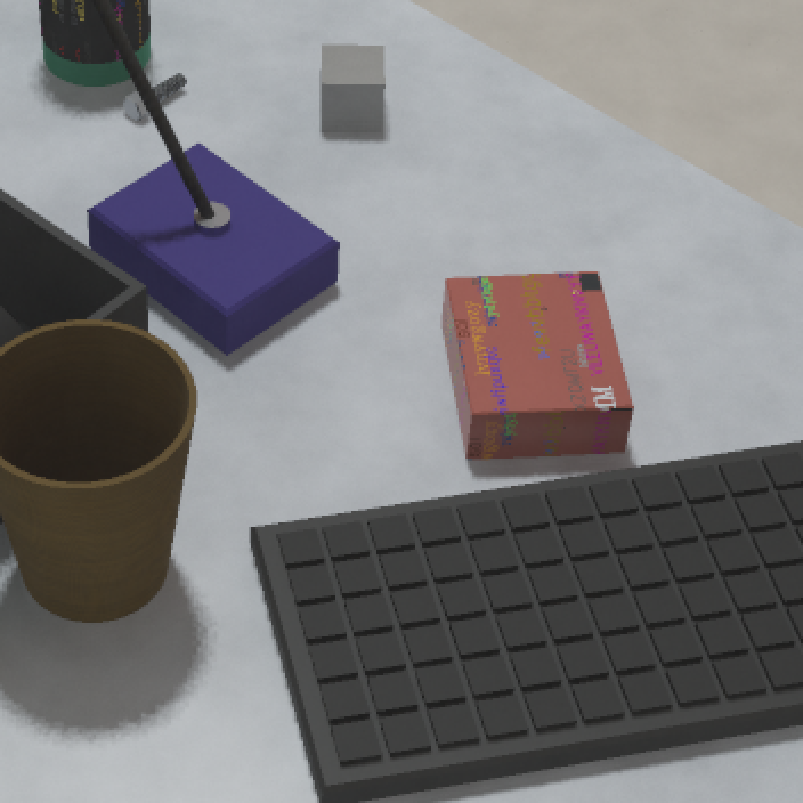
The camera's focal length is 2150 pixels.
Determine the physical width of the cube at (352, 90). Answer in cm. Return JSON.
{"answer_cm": 3.1}
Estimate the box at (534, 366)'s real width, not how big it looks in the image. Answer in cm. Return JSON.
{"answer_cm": 7.3}
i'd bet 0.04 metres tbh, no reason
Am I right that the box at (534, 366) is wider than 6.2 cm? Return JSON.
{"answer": true}
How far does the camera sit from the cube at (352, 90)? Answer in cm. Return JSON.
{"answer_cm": 106}
